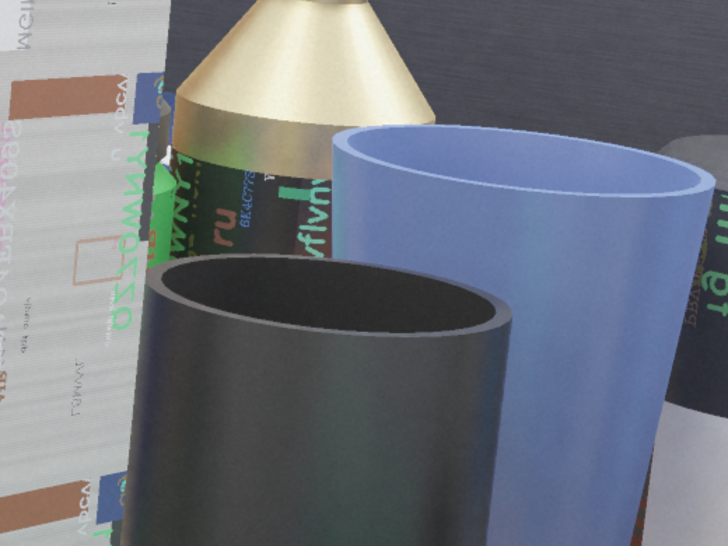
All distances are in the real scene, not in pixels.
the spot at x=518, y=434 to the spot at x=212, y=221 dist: 18 centimetres
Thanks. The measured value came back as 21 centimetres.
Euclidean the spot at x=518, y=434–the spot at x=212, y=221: 21 centimetres
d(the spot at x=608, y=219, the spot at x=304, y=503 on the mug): 12 centimetres
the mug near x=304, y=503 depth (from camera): 63 centimetres
